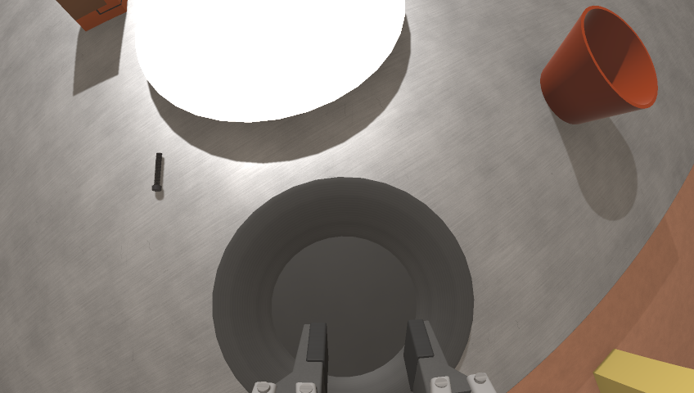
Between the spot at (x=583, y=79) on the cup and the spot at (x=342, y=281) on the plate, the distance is 0.23 metres.
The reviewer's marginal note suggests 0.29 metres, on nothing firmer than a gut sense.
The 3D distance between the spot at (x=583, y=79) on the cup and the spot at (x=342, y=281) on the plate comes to 0.23 metres.
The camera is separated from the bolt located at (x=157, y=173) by 0.22 metres.
